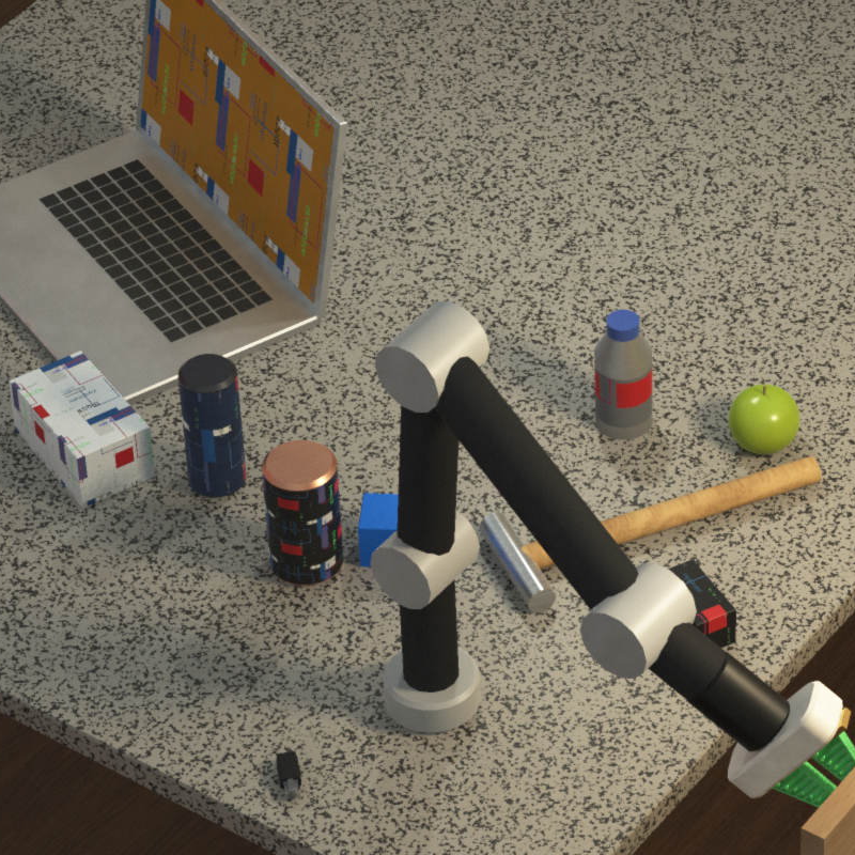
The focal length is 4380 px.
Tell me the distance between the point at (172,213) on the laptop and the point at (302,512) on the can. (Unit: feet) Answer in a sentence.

The distance from the point at (172,213) on the laptop to the point at (302,512) on the can is 1.8 feet.

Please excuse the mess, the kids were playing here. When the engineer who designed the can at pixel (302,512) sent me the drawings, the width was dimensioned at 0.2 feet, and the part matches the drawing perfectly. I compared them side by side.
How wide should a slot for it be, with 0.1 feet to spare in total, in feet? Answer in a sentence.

That would be 0.3 feet.

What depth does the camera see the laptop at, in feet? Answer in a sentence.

The depth at the laptop is 13.2 feet.

